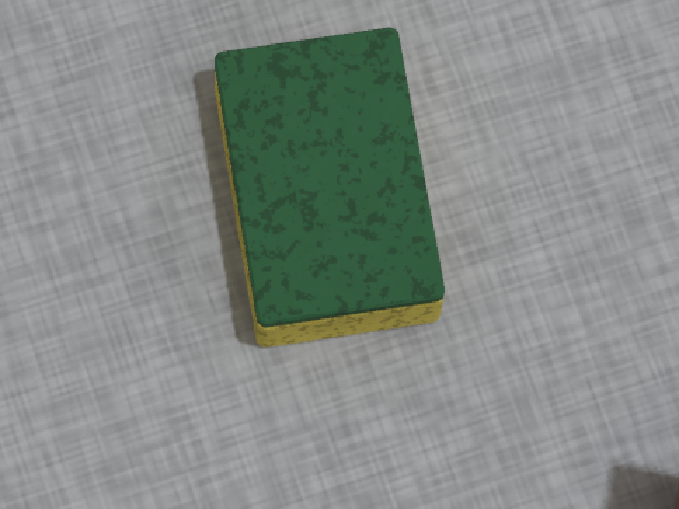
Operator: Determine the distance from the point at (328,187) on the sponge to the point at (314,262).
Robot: 0.03 m.
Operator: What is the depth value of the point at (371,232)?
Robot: 1.49 m.
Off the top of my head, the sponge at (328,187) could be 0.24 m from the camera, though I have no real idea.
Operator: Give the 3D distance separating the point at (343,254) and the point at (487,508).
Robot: 0.11 m.
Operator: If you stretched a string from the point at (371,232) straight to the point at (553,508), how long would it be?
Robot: 0.13 m.
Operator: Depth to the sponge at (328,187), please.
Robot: 1.5 m.
